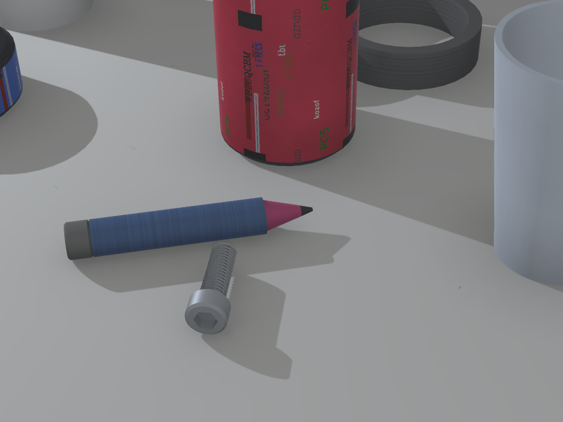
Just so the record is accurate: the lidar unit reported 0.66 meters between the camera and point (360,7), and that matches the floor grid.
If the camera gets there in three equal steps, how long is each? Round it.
0.22 meters
